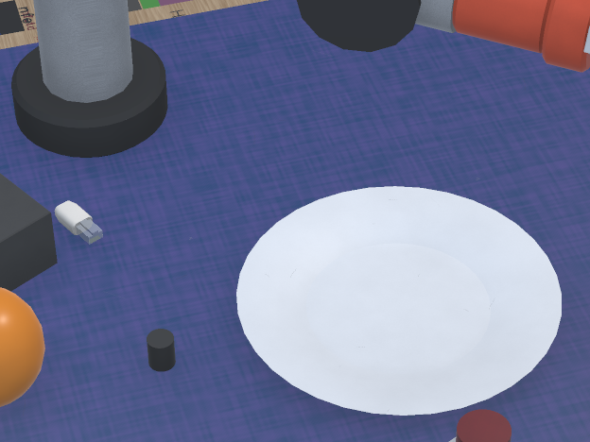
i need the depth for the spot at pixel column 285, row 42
1.494 metres

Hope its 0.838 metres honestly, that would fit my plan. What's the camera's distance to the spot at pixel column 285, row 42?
1.494 metres

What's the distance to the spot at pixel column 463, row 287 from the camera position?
1.291 metres

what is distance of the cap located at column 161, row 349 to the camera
1.228 metres

